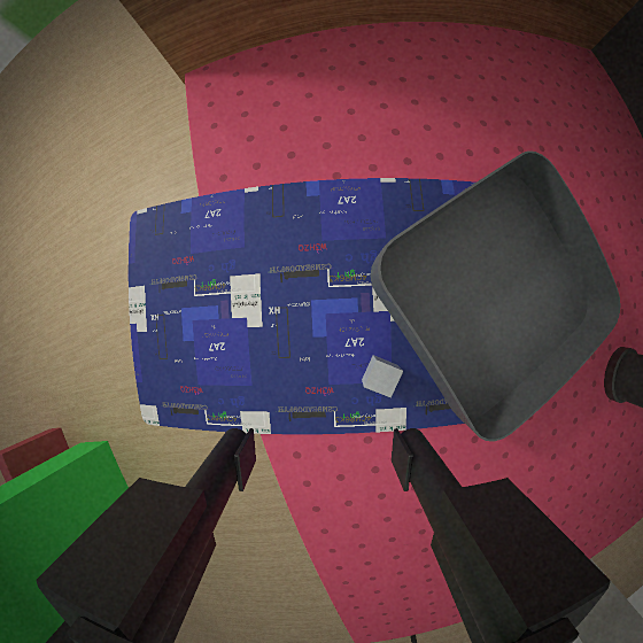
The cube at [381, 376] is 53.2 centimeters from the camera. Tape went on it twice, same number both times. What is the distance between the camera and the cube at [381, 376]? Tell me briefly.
Using the given value, 53.2 centimeters.

